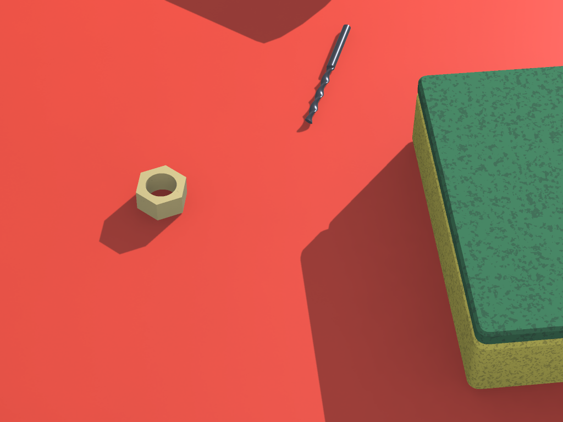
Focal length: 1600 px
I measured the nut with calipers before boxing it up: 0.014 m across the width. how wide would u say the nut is 0.014 m
